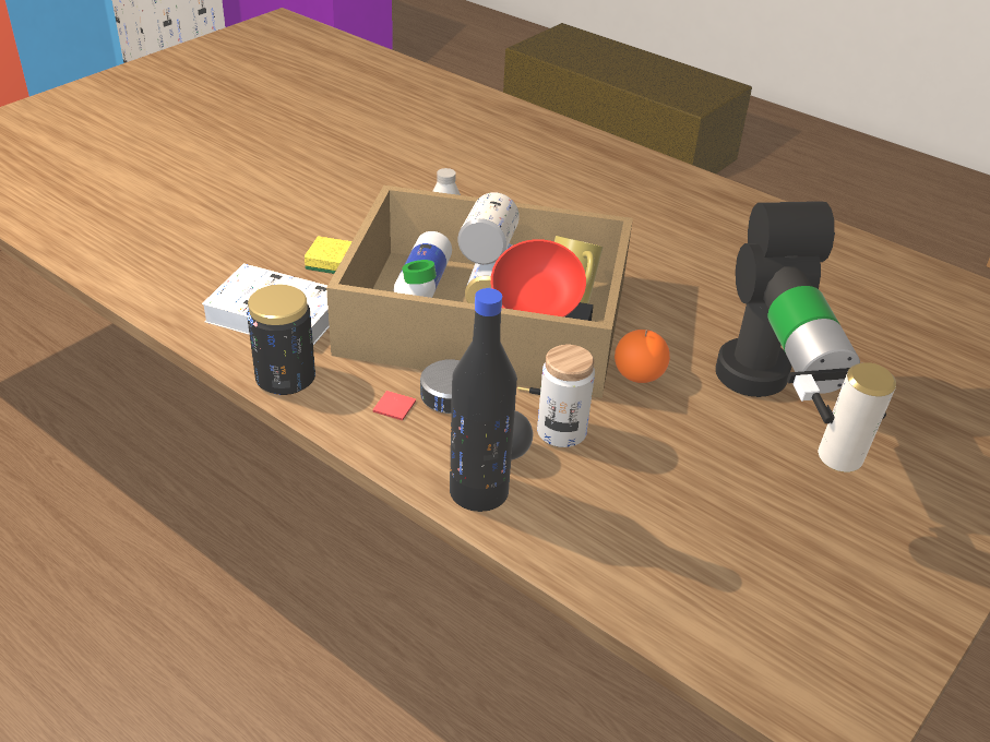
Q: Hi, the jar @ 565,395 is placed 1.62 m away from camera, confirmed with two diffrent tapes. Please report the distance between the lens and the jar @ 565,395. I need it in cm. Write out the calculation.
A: Distance ≈ 162.0 cm (from the question)
So the depth is 162.0 cm.
